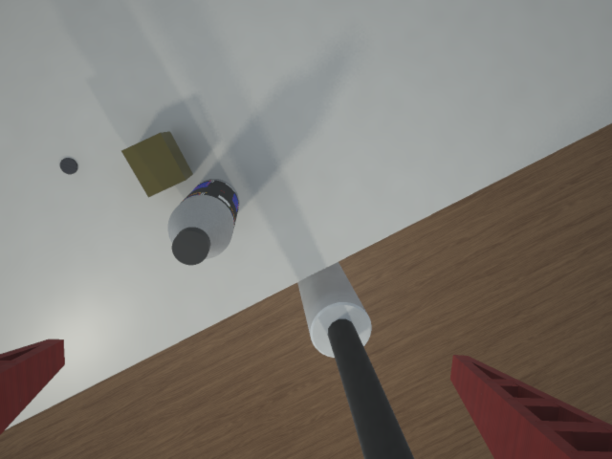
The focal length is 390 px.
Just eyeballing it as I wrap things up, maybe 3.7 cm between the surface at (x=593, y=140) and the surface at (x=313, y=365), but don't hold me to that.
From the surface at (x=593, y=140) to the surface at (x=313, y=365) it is 120.3 cm.
